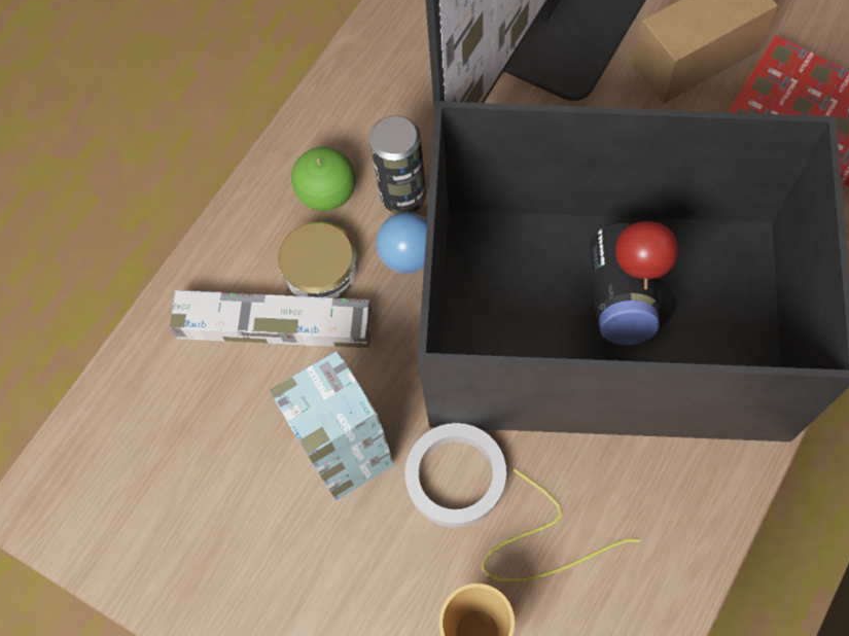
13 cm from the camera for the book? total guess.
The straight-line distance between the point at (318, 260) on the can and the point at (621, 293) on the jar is 33.4 cm.
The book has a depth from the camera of 127.1 cm.
